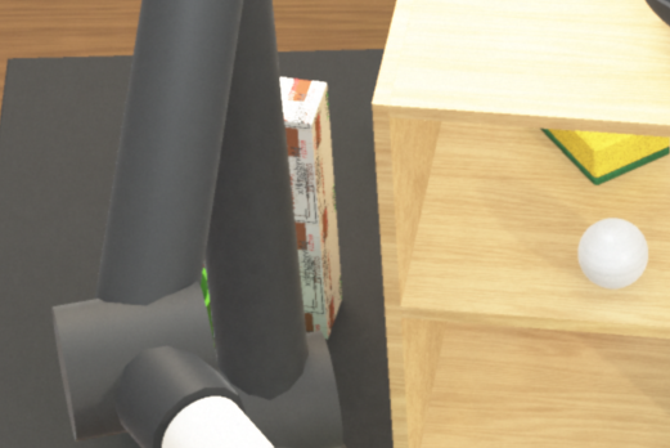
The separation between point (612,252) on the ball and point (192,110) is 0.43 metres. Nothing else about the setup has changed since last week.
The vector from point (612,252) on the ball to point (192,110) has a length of 0.43 metres.
